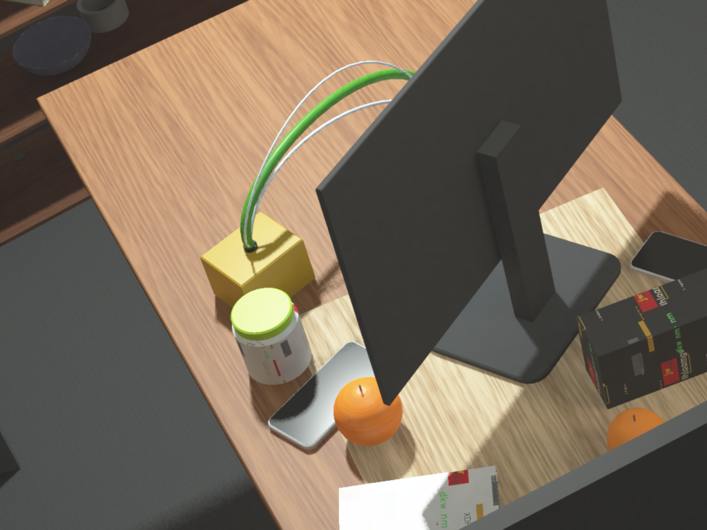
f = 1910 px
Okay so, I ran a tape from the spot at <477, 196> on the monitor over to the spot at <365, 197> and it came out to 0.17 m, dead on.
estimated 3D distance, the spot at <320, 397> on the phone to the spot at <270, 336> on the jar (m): 0.07
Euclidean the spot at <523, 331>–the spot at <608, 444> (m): 0.17
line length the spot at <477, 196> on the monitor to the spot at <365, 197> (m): 0.17
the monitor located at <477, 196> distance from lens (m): 1.58
